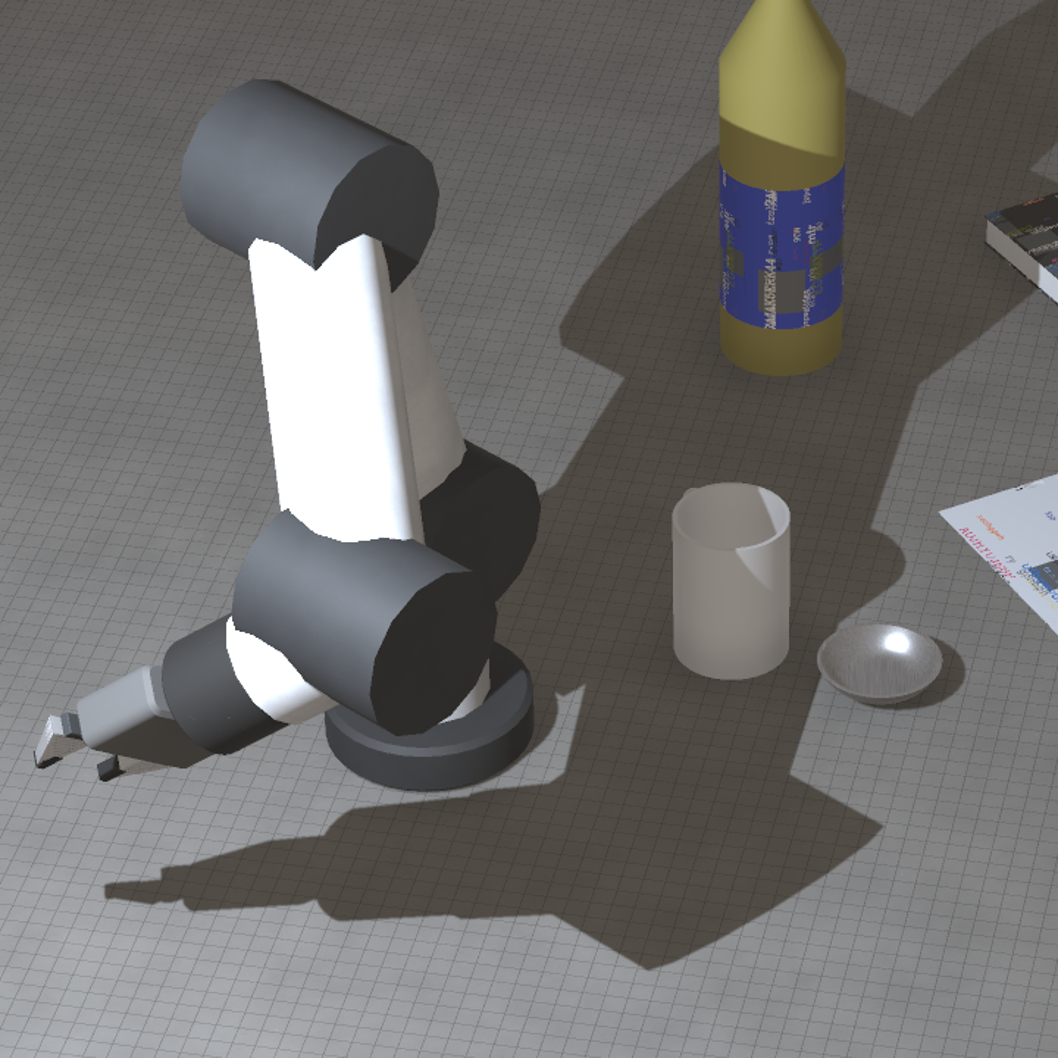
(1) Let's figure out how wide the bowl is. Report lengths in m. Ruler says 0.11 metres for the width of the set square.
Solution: Something like 0.08 metres.
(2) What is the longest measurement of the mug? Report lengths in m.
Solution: around 0.13 metres
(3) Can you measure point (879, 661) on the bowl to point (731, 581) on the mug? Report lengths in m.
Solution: They're about 0.12 metres apart.
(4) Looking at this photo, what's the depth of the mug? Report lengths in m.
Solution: Its depth is about 3.19 metres.
